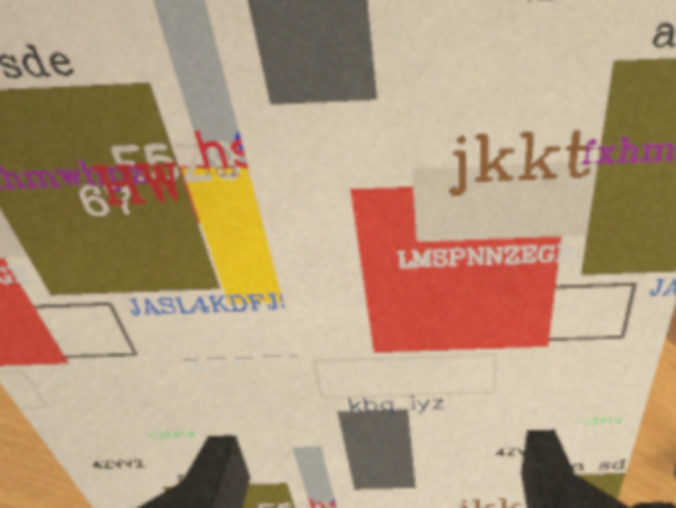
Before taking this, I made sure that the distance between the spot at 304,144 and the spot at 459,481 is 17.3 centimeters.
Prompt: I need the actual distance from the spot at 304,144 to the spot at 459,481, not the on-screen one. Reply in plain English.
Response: A string stretched from the spot at 304,144 to the spot at 459,481 would measure 17.3 centimeters.

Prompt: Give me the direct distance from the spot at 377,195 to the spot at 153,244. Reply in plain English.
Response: The spot at 377,195 and the spot at 153,244 are 7.6 centimeters apart.

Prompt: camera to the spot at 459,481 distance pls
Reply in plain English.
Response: The distance from the camera to the spot at 459,481 is 25.3 centimeters.

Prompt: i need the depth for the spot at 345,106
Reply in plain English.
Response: The z-distance from the camera to the spot at 345,106 is 16.4 centimeters.

